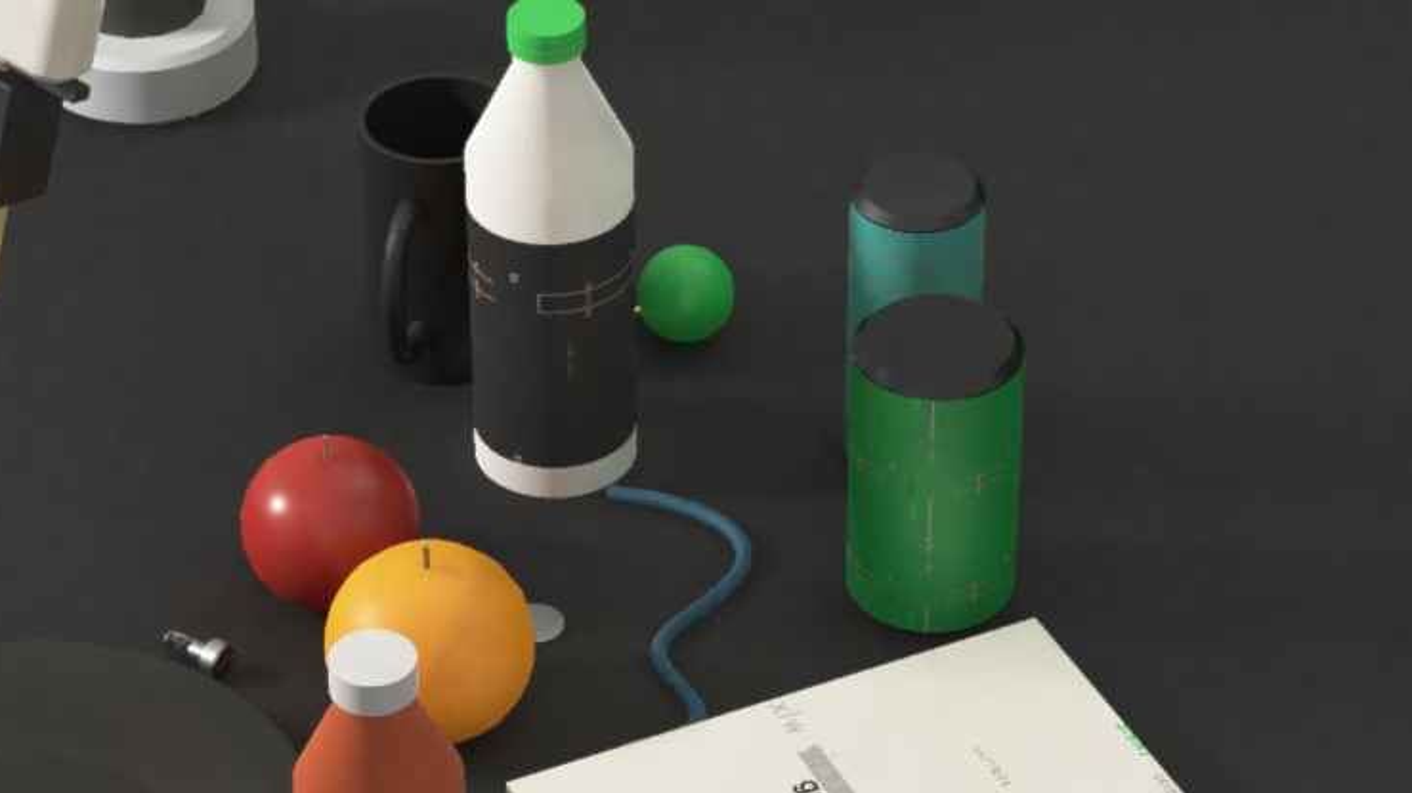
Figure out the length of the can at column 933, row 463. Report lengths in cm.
Probably 13 cm.
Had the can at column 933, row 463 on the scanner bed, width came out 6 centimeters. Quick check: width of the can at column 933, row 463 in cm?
6 cm
